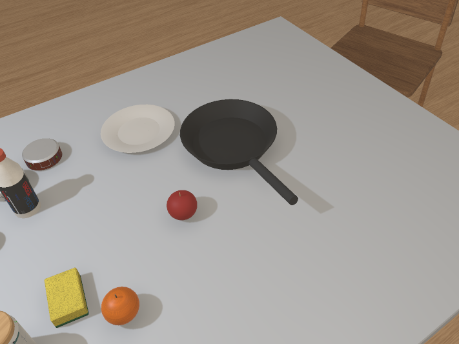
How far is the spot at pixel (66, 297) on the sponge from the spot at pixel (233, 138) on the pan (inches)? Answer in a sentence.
It's about 20.9 inches.
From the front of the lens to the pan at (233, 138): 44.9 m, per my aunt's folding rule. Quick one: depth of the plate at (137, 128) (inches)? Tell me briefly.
About 46.2 inches from the camera.
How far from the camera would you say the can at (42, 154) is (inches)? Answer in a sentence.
It's roughly 42 inches from the lens.
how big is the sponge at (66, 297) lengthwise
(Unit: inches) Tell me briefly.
Approximately 3.7 inches.
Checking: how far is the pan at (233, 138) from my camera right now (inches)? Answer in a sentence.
I think there's been a mix-up: it looks like 44.9 inches, not 44.9 m.
